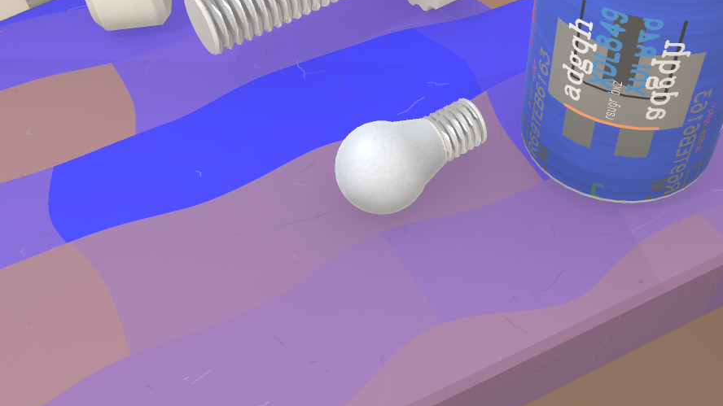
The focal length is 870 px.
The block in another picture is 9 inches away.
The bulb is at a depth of 8 inches.
